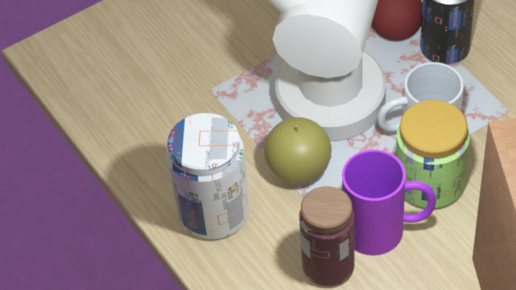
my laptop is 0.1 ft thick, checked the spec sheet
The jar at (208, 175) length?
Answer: ~0.5 ft
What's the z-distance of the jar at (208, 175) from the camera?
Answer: ~5.1 ft
